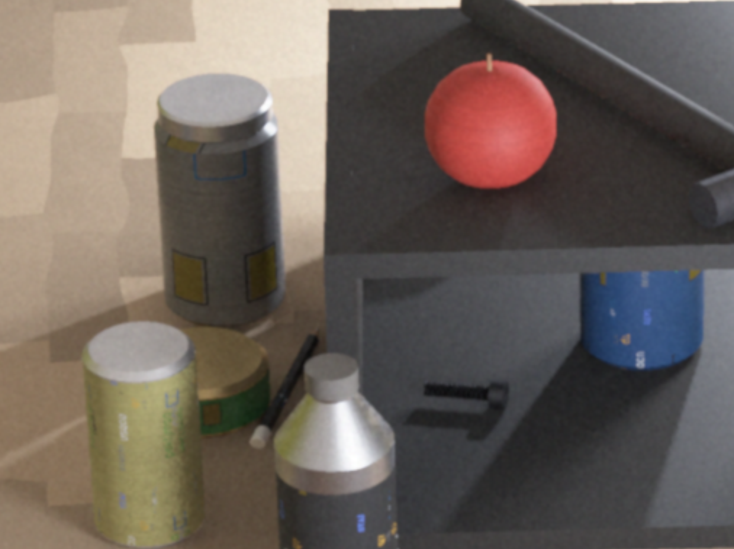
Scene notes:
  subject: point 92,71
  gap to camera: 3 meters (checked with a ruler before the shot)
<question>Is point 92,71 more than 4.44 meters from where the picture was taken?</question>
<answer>no</answer>
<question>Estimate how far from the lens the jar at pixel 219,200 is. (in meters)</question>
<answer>about 2.61 meters</answer>
